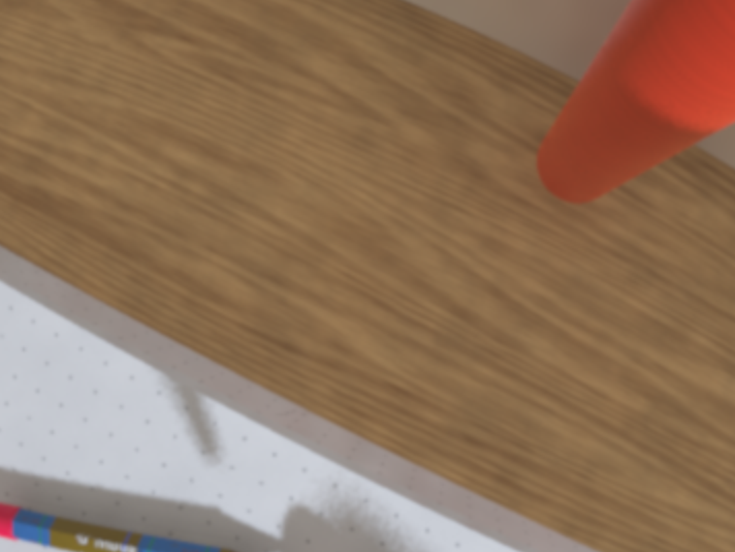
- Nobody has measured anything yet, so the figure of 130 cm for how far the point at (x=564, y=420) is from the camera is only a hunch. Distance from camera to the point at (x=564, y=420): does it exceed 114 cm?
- no
